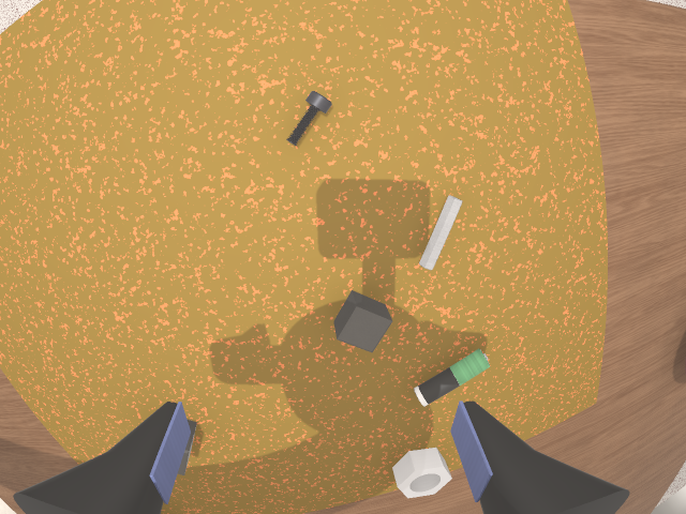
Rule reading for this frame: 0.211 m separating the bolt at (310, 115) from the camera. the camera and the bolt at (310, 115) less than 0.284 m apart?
Yes.

